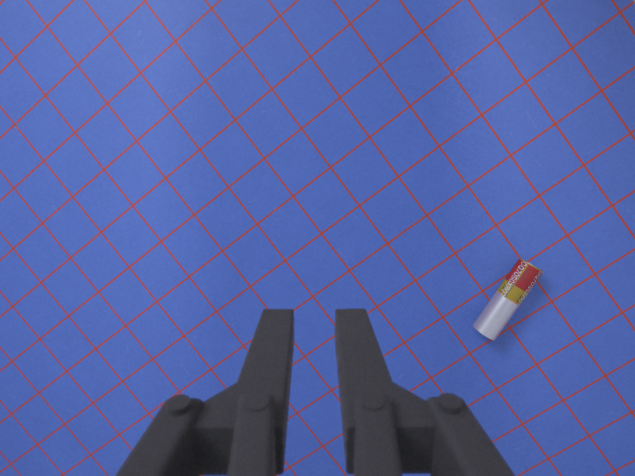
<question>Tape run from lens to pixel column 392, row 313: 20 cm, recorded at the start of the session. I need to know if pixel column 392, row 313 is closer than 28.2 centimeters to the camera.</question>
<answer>Yes.</answer>
